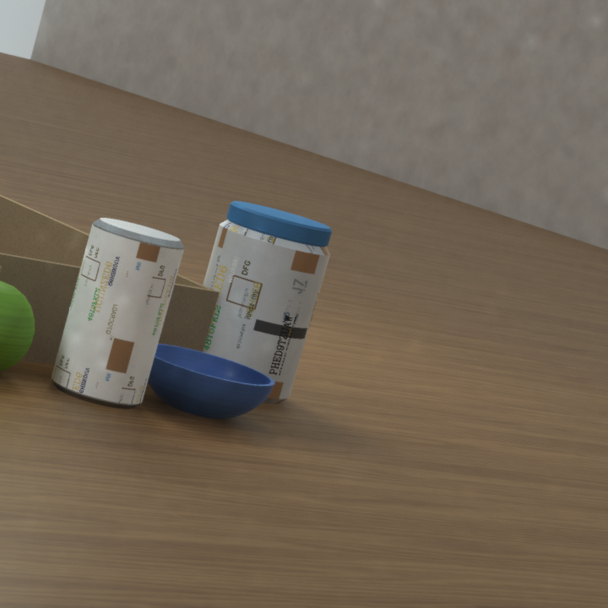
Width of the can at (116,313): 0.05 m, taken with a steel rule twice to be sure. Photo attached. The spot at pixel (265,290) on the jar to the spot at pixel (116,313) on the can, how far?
It comes to 0.16 m.
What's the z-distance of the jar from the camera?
1.24 m from the camera.
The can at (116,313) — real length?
It's 0.1 m long.
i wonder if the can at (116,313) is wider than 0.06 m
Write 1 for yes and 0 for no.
0
